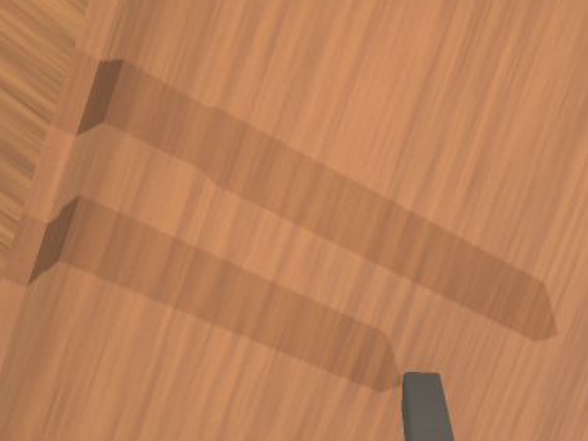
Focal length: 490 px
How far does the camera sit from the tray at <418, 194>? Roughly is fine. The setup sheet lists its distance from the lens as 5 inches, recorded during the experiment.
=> The camera is 5 inches from the tray at <418, 194>.
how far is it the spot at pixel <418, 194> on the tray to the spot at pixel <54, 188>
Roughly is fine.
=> 3 inches
